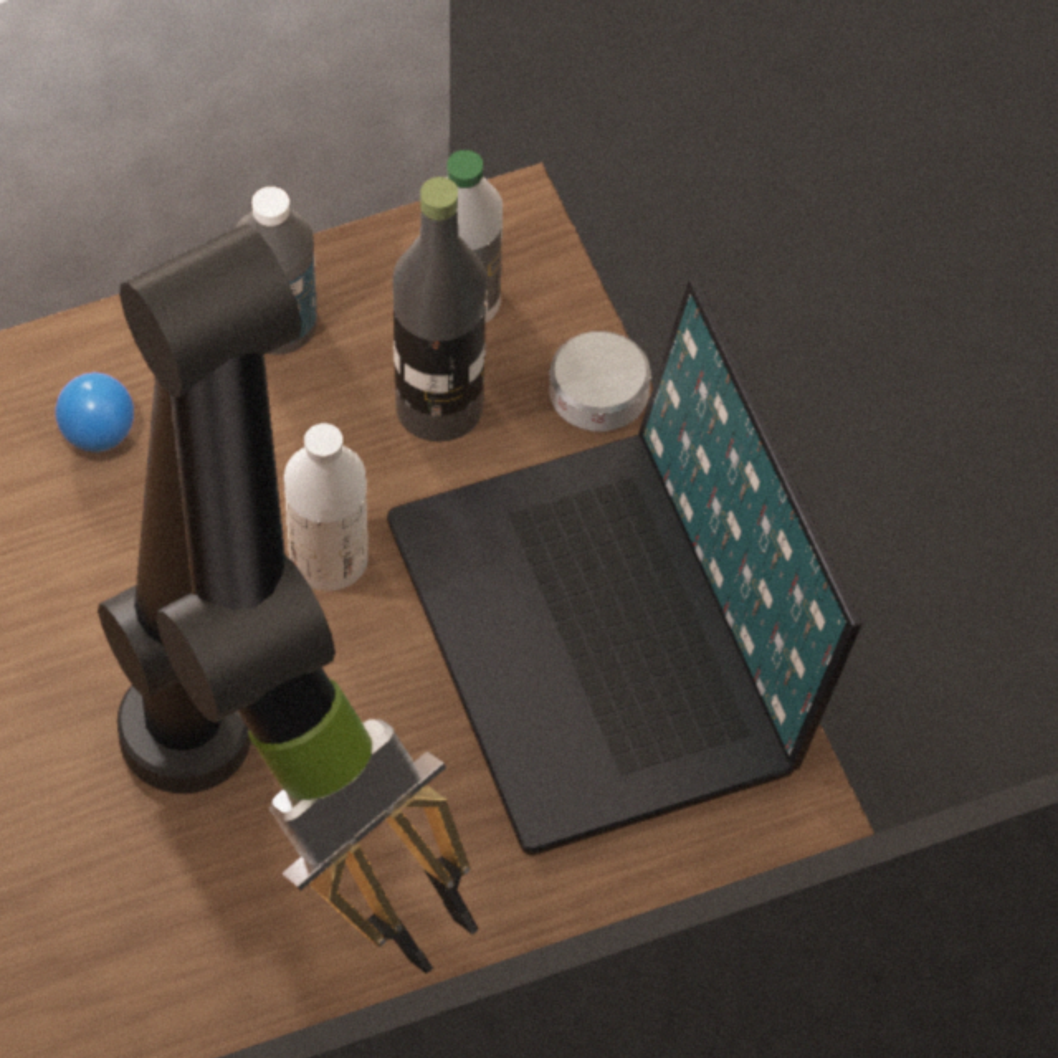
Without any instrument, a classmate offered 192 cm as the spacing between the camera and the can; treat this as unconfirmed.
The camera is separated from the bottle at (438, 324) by 331 cm.
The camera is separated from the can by 344 cm.
